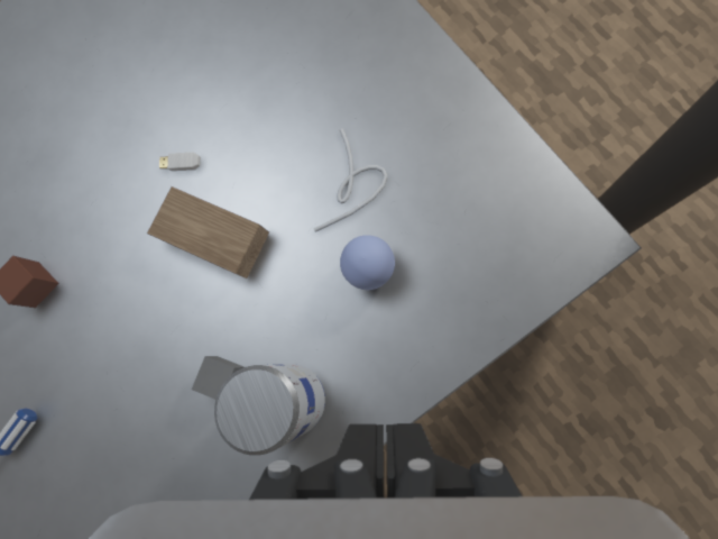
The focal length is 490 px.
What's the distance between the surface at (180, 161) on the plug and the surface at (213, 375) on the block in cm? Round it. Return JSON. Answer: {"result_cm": 25}
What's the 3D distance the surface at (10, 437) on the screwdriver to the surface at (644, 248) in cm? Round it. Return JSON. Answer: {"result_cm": 137}
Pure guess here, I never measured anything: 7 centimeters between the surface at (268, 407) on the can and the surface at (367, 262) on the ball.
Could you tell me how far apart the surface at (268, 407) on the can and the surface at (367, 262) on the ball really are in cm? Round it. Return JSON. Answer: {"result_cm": 16}
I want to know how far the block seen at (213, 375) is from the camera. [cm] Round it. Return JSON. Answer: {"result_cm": 51}
